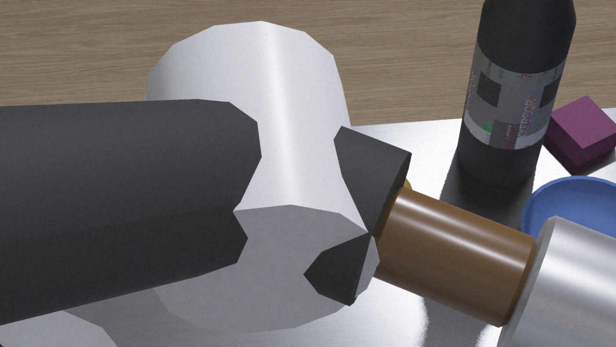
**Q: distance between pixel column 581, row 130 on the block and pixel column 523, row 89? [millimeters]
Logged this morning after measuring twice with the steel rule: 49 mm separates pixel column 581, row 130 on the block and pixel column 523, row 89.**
49 mm

